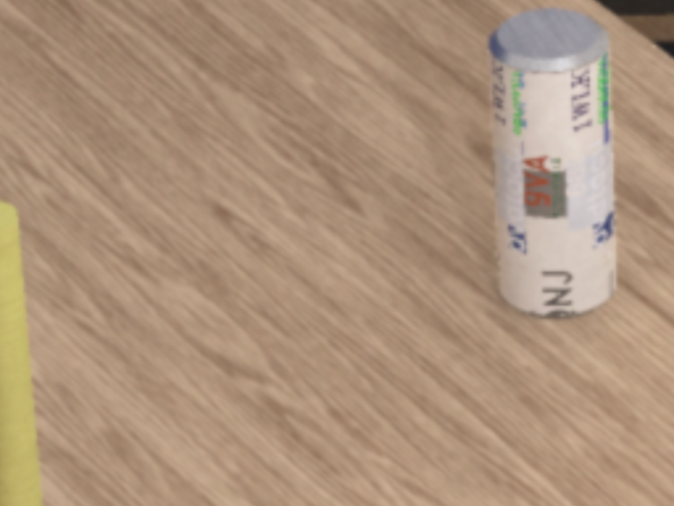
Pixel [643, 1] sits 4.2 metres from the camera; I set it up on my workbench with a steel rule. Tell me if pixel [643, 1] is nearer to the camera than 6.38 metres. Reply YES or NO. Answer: YES.
